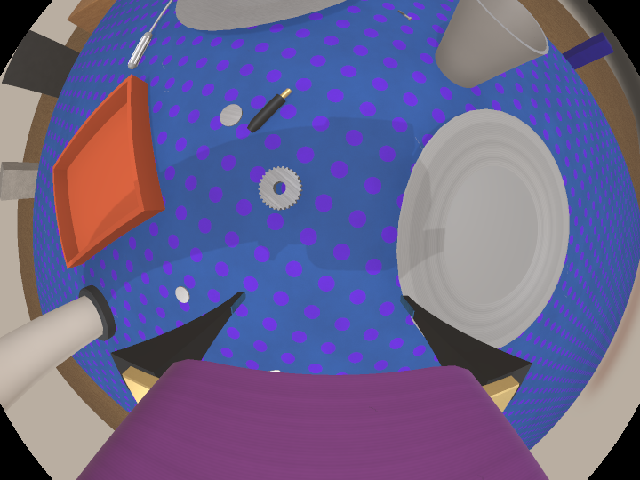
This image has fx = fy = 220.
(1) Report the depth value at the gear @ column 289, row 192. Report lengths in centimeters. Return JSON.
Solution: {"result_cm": 18}
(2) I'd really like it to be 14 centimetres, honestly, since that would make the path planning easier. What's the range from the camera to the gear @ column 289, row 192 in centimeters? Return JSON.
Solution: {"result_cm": 18}
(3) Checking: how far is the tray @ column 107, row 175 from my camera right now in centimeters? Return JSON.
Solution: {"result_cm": 18}
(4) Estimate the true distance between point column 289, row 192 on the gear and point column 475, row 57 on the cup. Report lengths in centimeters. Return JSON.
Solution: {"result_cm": 20}
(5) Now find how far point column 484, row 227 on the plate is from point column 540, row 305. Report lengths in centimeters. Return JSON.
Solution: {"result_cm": 14}
